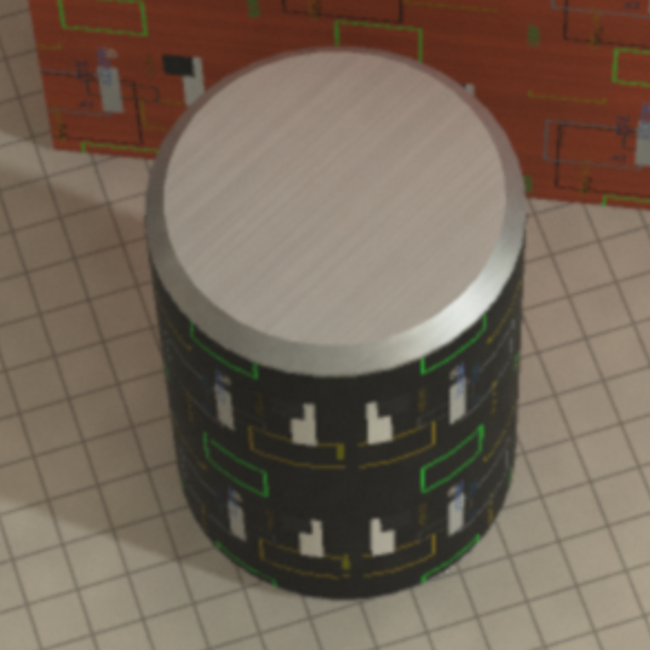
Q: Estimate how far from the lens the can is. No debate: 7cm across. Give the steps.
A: True span ≈ 7.0 cm (your figure)
Edge pixels: (158, 323), (520, 323)
Apparent span = 520 − 158 = 362 px
Focal length ≈ 3680 px
Depth = focal length × true span / apparent span = 3680 × 7.0 / 362 = 71.2 cm
